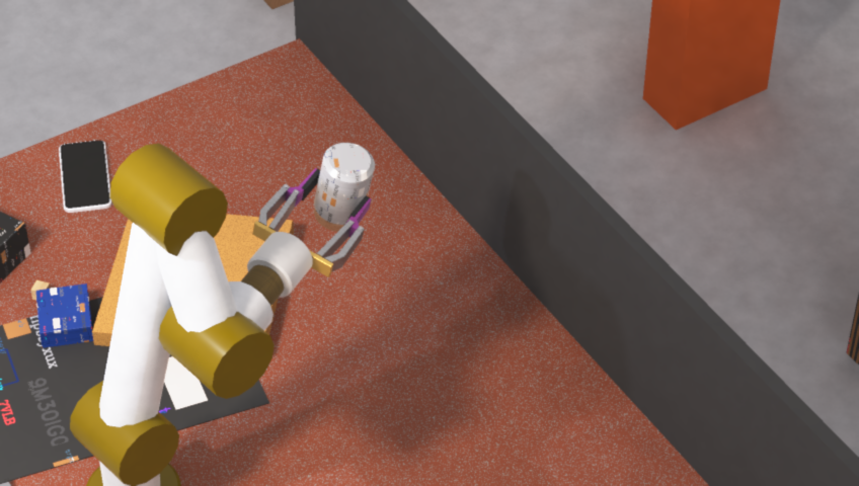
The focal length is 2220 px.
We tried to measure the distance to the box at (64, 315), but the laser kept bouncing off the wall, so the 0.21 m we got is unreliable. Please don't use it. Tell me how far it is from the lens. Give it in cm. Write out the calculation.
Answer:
Physical size ≈ 7.2 cm
Endpoints: (38, 319), (91, 312)
Size in the image = sqrt((91 - 38)^2 + (319 - 312)^2) = 53 px
Depth = focal length * physical size / size in the image = 2220 * 7.2 / 53 = 301.6 cm
